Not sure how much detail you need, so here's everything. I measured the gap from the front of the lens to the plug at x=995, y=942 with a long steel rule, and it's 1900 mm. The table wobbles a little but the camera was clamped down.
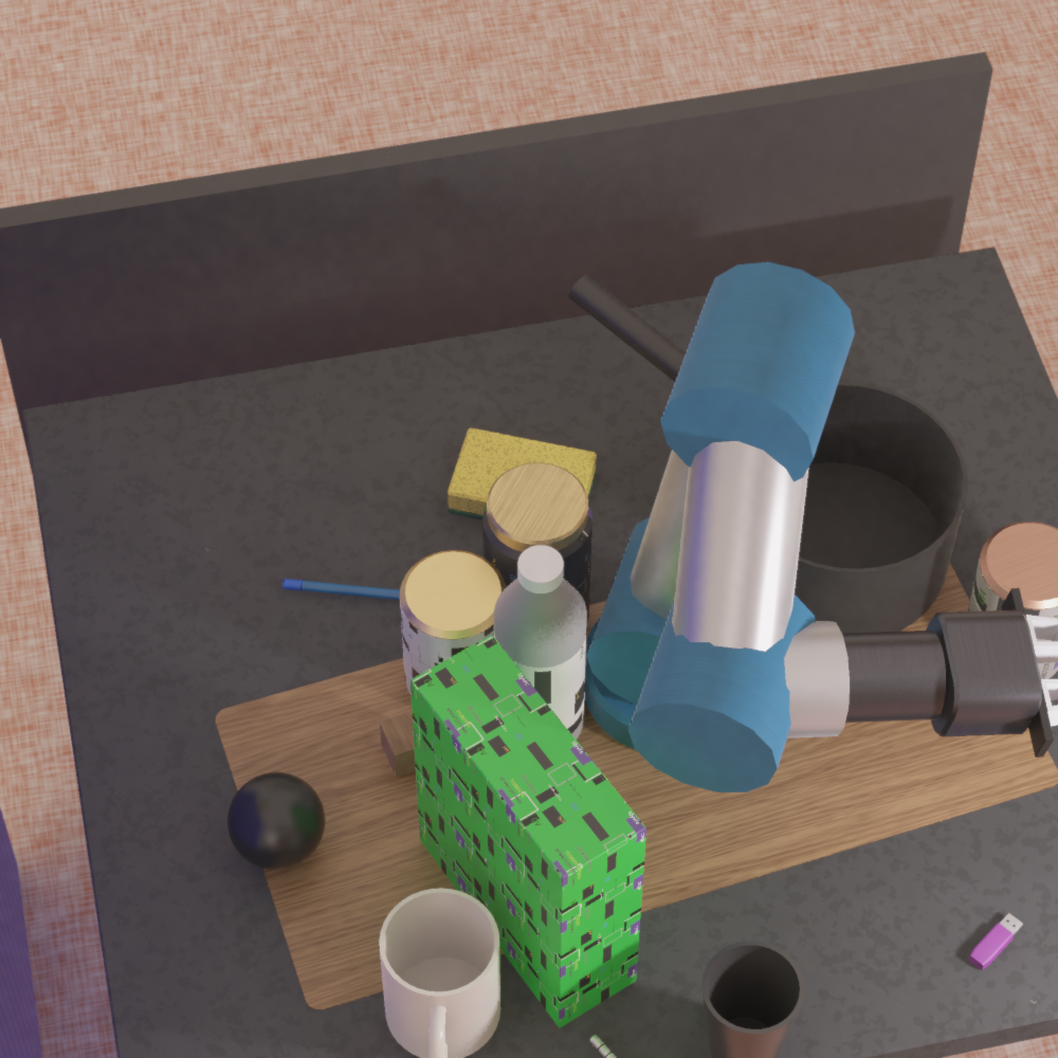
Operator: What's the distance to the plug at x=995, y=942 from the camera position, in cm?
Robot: 190
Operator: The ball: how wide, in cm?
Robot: 6
